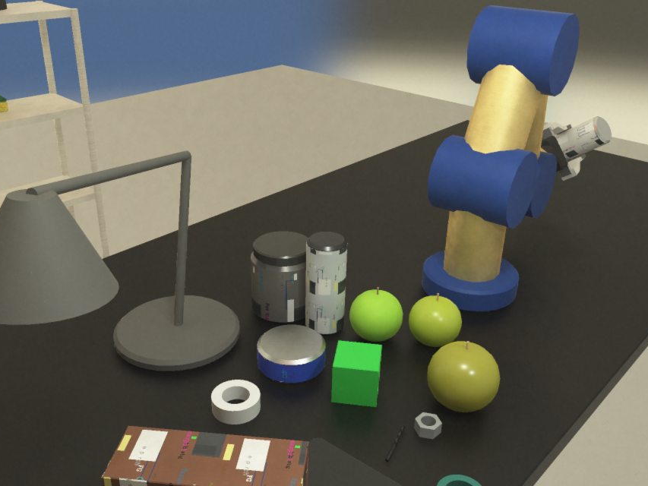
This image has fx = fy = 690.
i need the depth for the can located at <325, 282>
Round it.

~88 cm

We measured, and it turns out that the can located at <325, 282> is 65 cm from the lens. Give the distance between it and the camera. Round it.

65 cm

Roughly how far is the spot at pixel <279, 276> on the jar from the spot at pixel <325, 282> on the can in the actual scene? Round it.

~5 cm

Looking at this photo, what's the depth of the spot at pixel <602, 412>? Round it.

~165 cm

